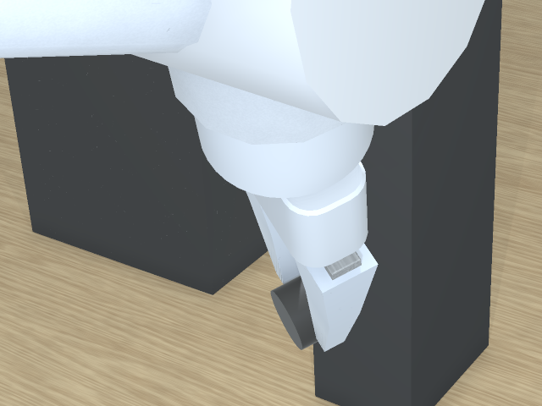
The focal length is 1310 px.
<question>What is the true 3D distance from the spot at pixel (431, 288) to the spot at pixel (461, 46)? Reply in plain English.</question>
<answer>I get 1.6 m.</answer>
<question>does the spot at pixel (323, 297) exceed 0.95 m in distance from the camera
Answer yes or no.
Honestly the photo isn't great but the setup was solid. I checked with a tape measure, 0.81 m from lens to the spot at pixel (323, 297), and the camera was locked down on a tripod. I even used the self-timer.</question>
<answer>no</answer>
